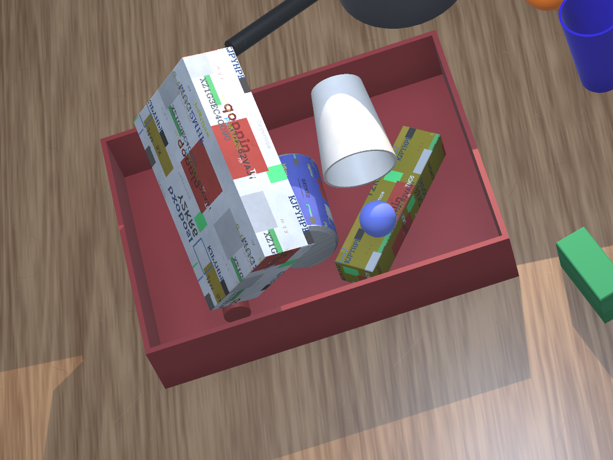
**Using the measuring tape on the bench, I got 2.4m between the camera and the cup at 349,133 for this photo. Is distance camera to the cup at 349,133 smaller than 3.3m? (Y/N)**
Y

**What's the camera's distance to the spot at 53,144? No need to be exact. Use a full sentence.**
Relative to the camera, the spot at 53,144 sits at a depth of 2.7m.

